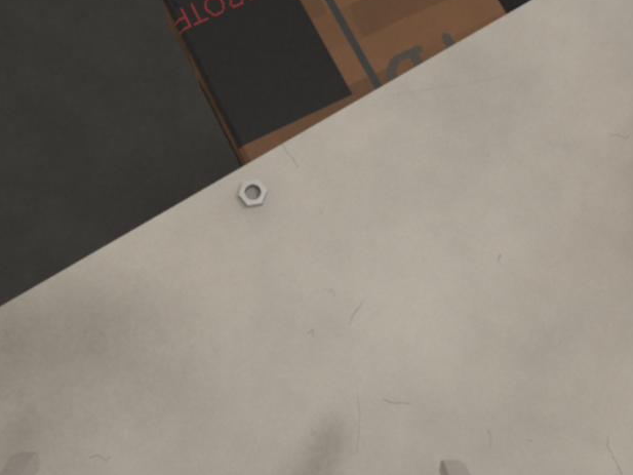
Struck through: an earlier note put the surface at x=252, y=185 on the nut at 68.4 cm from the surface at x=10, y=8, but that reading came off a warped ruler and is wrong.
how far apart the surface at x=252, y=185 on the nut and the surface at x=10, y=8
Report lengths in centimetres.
91.1 cm
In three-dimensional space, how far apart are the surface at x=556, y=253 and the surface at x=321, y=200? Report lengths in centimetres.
9.3 cm
